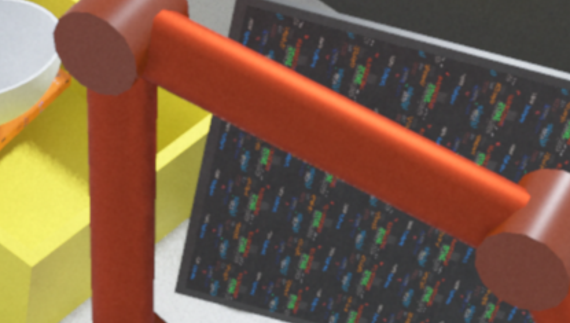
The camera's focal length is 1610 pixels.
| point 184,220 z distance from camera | 160.8 cm. |
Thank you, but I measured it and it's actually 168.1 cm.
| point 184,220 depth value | 168.1 cm. |
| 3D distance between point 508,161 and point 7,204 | 57.5 cm. |
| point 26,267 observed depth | 144.3 cm. |
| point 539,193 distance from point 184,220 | 63.2 cm. |
